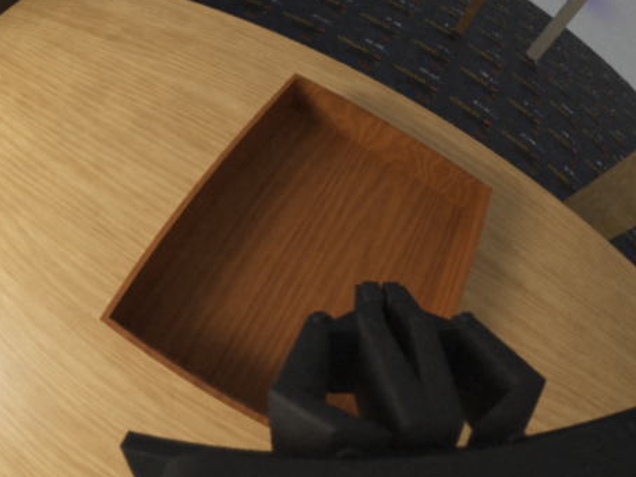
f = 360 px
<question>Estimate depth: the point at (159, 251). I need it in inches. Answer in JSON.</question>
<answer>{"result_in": 10.3}</answer>
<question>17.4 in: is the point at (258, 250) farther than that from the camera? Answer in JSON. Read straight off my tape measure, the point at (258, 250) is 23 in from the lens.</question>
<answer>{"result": true}</answer>
